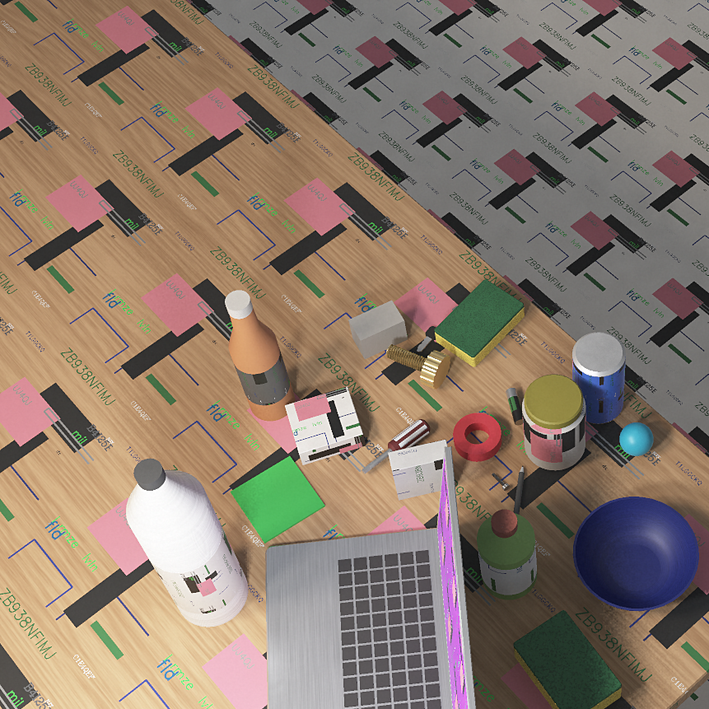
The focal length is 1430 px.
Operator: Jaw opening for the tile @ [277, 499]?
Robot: about 9 centimetres
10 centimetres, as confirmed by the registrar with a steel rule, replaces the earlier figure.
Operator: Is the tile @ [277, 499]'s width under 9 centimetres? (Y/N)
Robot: N
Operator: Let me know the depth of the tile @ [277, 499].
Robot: about 208 centimetres
